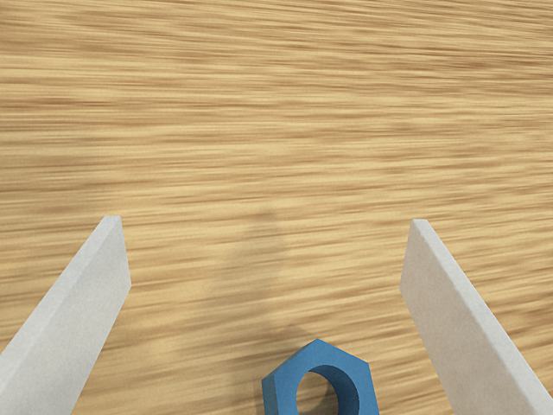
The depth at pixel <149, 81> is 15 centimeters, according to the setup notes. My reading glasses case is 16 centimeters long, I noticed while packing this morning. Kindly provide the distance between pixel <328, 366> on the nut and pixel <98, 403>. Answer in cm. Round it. 6 centimeters
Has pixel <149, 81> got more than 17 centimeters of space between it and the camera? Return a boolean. false
